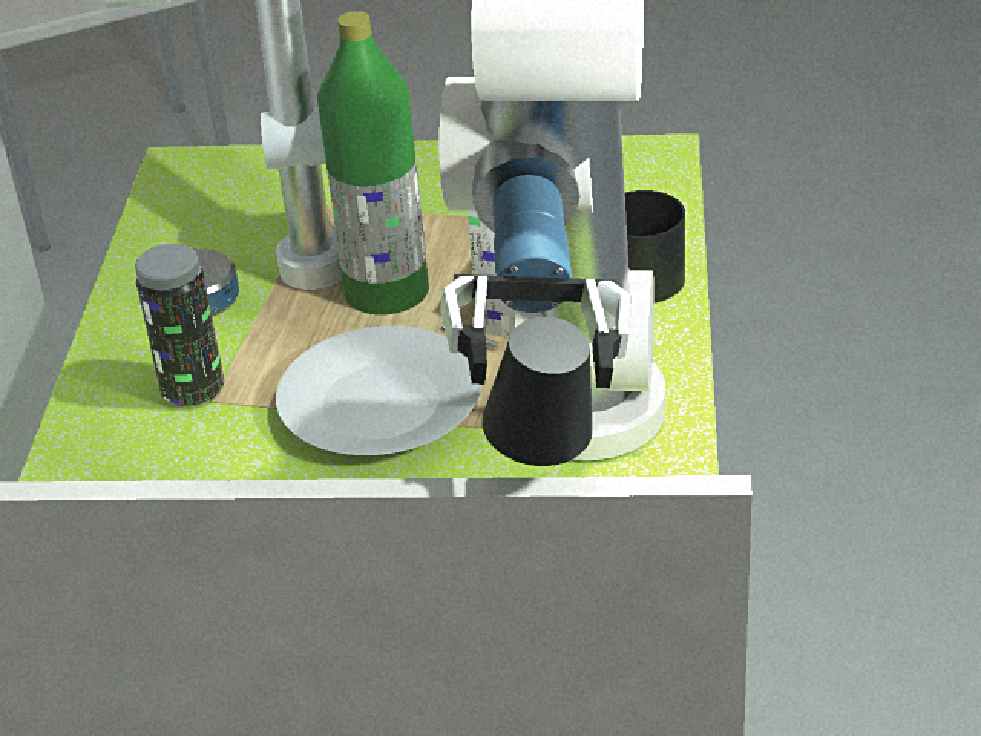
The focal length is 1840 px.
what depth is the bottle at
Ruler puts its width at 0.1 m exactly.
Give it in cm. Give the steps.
Real size = 10.0 cm (your figure)
Opposite edges: (326, 167), (414, 157)
Size in the image = √((414 − 326)² + (167 − 157)²) = 89 px
Depth = focal length × real size ÷ size in the image = 1840 × 10.0 ÷ 89 = 206.7 cm
